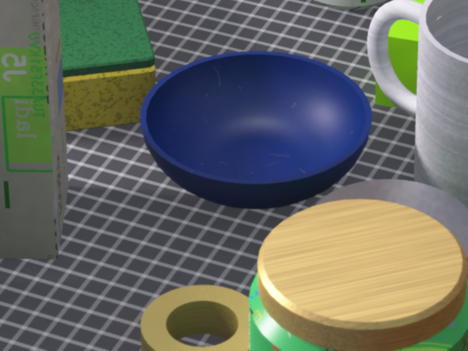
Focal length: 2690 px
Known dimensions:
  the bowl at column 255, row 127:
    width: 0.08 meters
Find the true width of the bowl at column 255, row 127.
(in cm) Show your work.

Actual size ≈ 8.0 cm (given)
No estimate is needed, so the answer is 8.0 cm.
